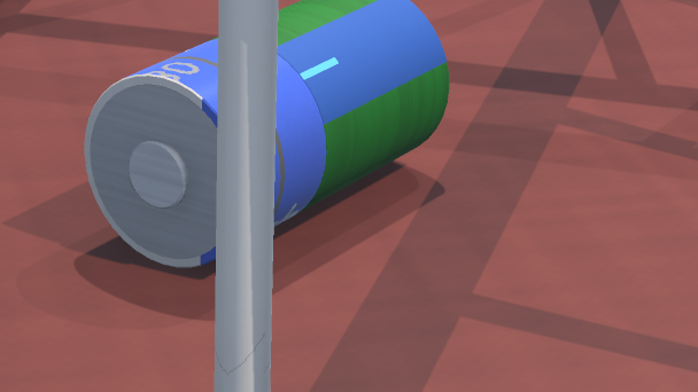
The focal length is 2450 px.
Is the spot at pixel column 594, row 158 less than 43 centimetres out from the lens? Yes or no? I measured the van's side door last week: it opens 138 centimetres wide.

yes

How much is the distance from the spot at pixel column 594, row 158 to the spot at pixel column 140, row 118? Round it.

8 centimetres

